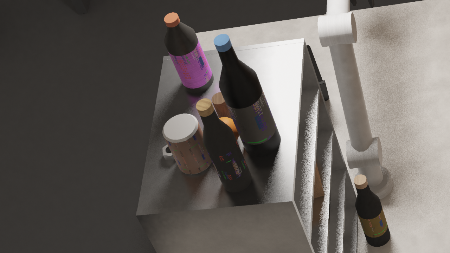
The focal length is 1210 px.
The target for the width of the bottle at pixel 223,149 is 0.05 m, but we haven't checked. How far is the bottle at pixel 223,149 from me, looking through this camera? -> 2.28 m.
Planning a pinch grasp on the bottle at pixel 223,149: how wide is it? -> 0.06 m.
